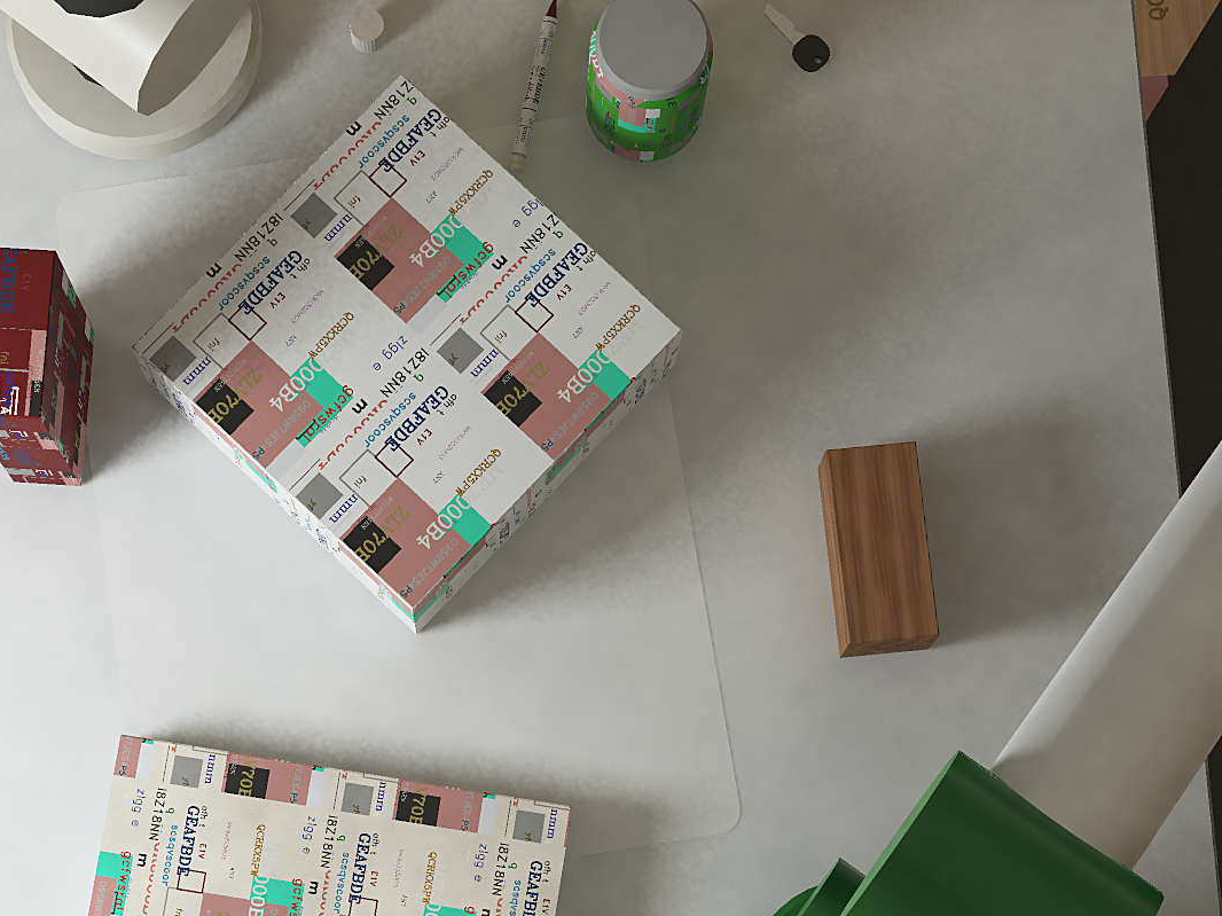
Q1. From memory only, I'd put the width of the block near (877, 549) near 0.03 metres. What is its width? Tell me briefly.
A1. About 0.05 metres.

